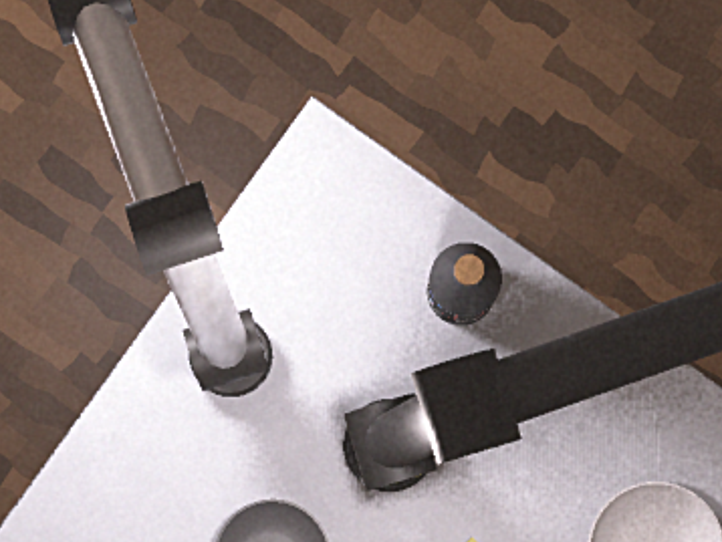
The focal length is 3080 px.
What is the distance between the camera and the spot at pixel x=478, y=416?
The spot at pixel x=478, y=416 is at a depth of 2.7 m.
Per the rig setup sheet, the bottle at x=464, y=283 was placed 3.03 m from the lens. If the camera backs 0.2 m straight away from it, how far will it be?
That comes to 3.23 m.
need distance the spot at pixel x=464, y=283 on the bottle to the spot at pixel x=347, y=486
The 3D distance between the spot at pixel x=464, y=283 on the bottle and the spot at pixel x=347, y=486 comes to 0.37 m.
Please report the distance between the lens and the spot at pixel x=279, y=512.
In camera coordinates, the spot at pixel x=279, y=512 has a depth of 3.29 m.
